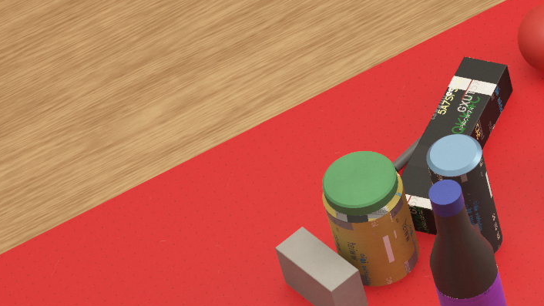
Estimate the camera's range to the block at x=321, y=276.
around 12.9 feet
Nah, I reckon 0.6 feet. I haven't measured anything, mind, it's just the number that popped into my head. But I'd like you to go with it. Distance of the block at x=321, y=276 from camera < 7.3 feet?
no
